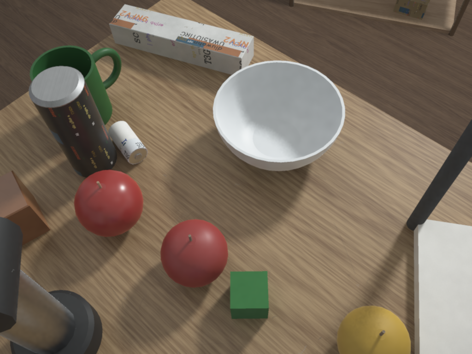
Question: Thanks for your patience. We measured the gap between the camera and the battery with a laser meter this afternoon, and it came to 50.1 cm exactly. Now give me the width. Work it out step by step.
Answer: Distance from the camera ≈ 50.1 cm (your figure)
Edge pixels: (119, 148), (136, 136)
Span in pixels = √((136 - 119)² + (148 - 136)²) = 21 px
Focal length ≈ 460 px
Real span = distance from the camera × span in pixels / focal length = 50.1 × 21 / 460 = 2.3 cm
